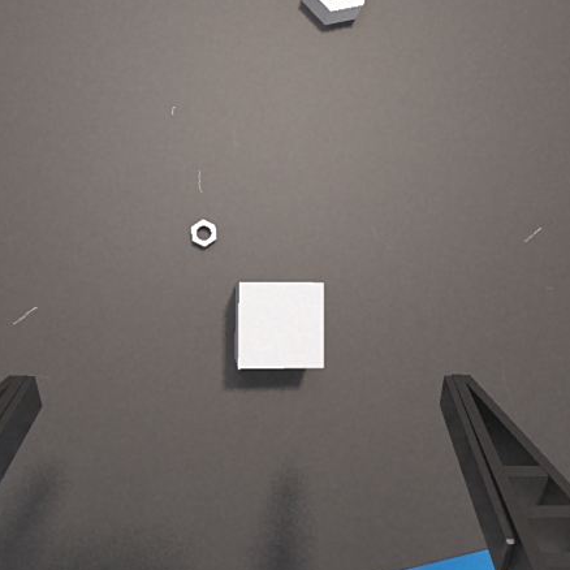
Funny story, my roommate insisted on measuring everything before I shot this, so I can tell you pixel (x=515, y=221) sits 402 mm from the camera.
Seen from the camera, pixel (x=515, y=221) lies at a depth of 402 mm.
